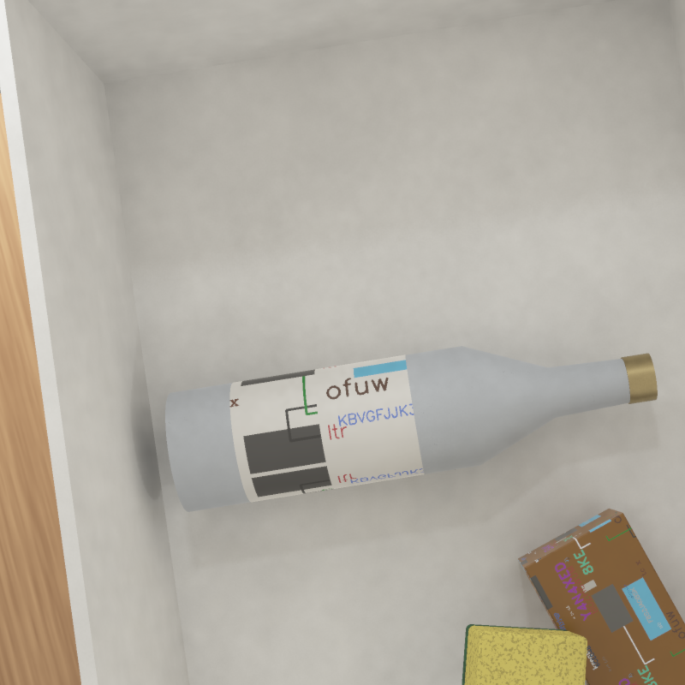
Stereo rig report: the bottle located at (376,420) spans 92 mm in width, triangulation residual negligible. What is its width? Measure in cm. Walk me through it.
Physical span = 9.2 cm (given)
So the width is 9.2 cm.
